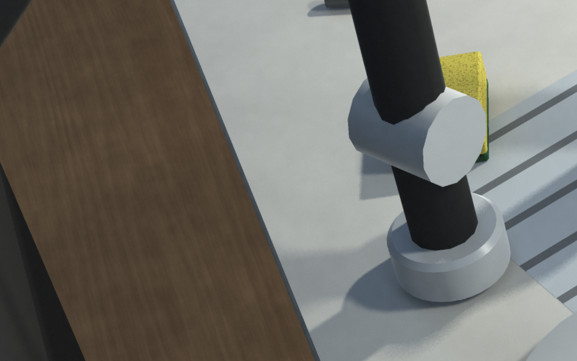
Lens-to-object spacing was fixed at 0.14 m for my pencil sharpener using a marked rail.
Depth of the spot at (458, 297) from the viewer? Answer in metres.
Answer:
1.42 m
